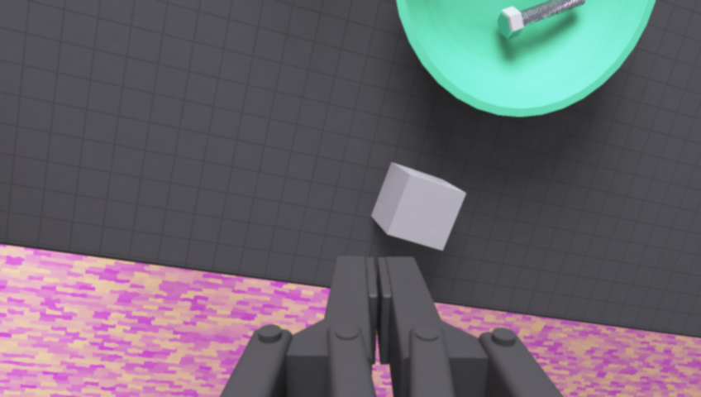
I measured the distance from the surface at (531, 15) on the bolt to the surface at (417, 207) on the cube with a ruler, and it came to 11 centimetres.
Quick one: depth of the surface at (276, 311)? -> 155.1 centimetres
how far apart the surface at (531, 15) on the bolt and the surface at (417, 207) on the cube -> 11 centimetres
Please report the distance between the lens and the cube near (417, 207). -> 24.6 centimetres
